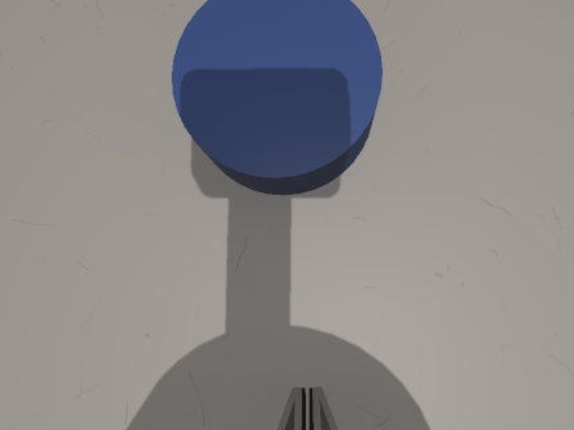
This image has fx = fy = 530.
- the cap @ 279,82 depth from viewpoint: 0.141 metres.
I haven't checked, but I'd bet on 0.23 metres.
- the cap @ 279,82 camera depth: 0.141 metres.
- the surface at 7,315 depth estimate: 0.165 metres.
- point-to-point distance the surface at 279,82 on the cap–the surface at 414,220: 0.057 metres.
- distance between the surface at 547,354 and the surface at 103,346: 0.132 metres.
